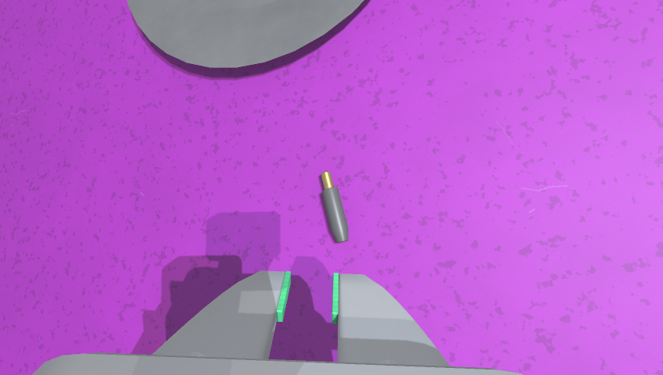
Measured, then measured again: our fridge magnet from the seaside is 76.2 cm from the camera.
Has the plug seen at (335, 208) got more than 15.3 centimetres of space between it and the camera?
yes
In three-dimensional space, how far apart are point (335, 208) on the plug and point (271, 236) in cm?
About 4.6 centimetres apart.
